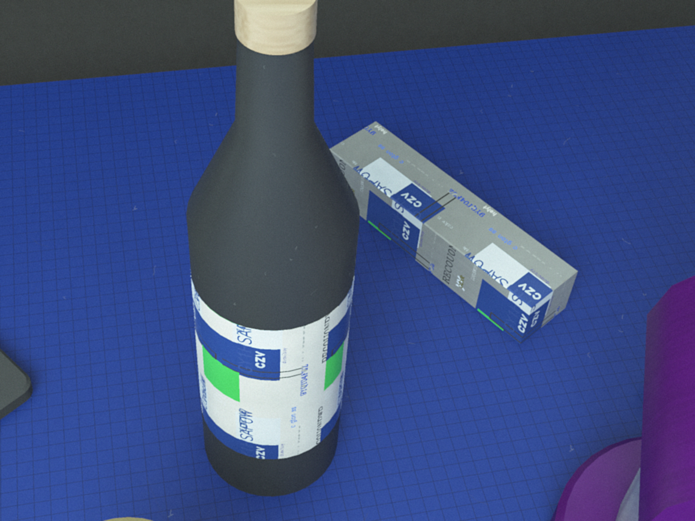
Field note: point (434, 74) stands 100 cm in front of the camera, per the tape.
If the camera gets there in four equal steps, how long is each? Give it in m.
0.25 meters.
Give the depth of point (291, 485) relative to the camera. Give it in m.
0.697 meters.
